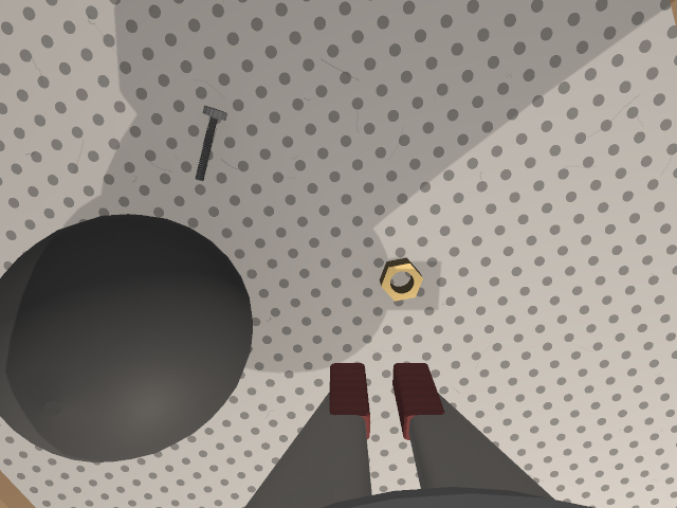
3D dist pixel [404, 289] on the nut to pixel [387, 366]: 3.4 cm.
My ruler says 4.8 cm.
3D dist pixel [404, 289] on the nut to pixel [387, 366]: 4.8 cm.
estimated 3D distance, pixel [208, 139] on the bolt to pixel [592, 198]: 18.1 cm.
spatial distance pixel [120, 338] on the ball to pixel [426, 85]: 15.4 cm.
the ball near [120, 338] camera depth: 11.6 cm.
